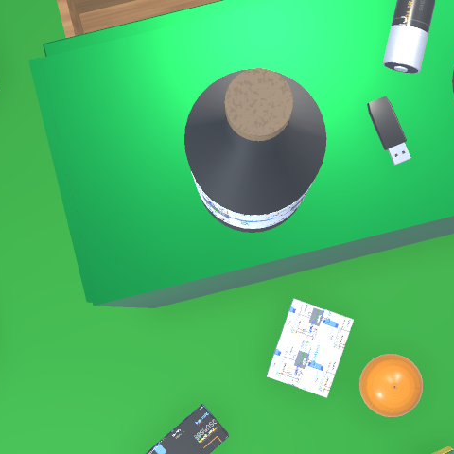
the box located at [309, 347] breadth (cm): 7.3
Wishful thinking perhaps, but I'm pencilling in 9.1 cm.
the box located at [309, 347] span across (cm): 7.3
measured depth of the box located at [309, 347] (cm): 140.2
